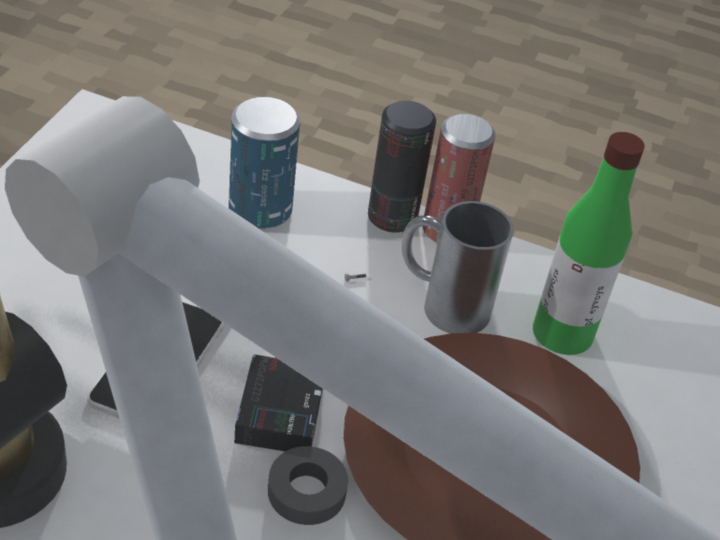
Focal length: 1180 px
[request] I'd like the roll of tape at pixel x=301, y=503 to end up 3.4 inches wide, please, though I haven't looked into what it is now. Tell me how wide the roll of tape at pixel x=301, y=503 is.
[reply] 2.6 inches.
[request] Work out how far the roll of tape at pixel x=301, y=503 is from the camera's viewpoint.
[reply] 37.3 inches.
